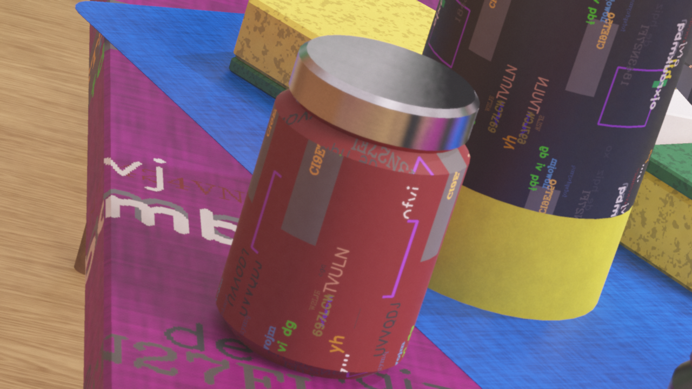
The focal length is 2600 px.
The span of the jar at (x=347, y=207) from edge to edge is 6.3 cm.
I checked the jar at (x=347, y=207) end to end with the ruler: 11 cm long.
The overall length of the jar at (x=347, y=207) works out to 11 cm.
